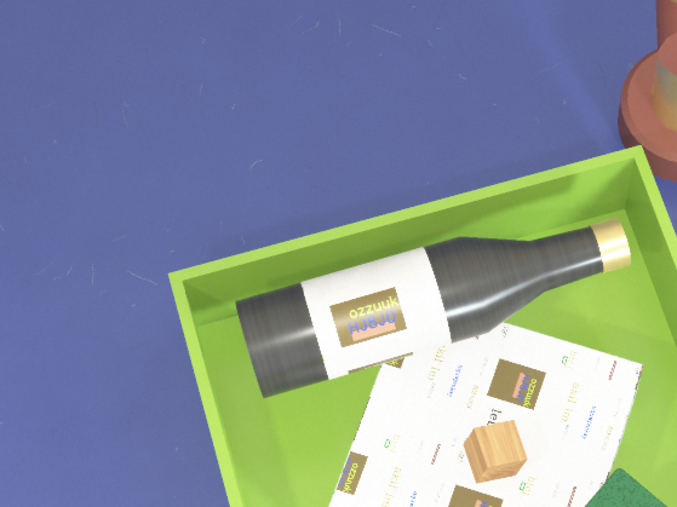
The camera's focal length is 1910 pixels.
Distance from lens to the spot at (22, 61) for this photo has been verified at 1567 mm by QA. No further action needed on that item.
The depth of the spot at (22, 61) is 1567 mm.
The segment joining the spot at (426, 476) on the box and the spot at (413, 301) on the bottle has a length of 125 mm.
